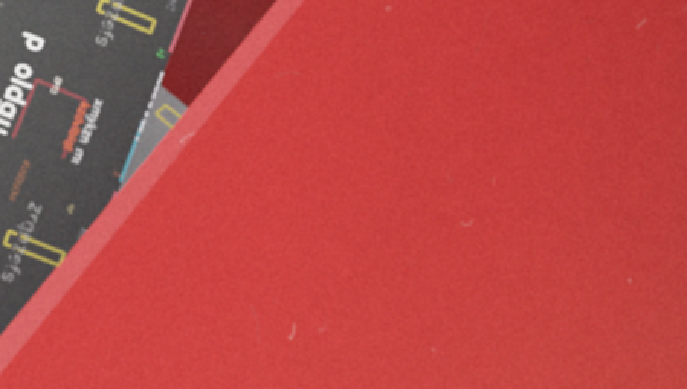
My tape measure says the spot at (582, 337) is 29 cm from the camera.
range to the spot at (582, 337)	29 cm
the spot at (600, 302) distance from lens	29.3 cm
